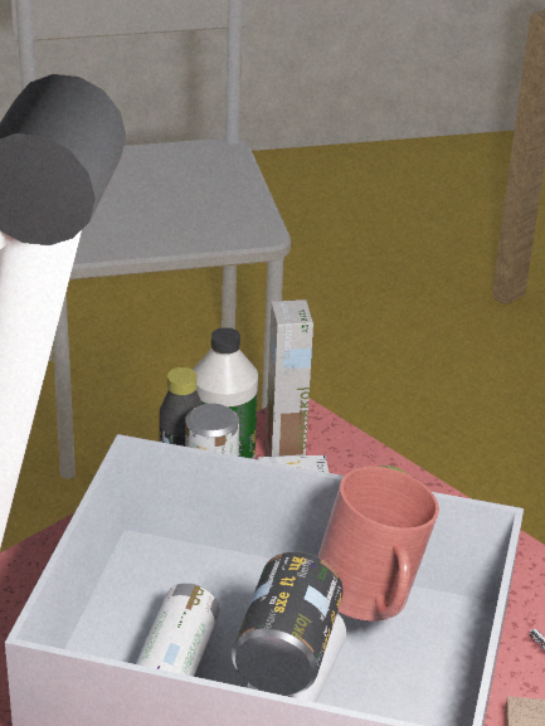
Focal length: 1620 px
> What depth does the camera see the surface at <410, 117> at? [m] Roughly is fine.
Somewhere near 4.1 meters.
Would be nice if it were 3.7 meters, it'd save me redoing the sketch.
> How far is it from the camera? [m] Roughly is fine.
About 4.1 meters from the camera.
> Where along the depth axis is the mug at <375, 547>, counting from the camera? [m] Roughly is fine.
The camera is 1.4 meters from the mug at <375, 547>.
